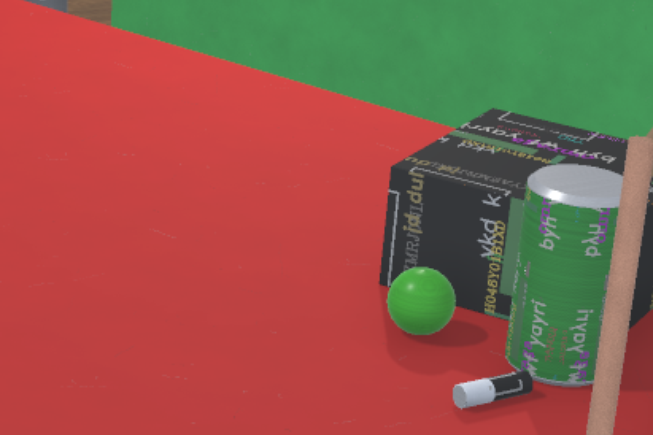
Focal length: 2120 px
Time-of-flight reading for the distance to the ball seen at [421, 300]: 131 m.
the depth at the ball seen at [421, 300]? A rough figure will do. 131 m can't be right. It looks like about 131 centimeters.
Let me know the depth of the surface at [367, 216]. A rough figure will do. Approximately 152 centimeters.
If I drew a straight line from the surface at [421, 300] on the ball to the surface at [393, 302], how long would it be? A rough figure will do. I get 2 centimeters.
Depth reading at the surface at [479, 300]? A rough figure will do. 137 centimeters or so.
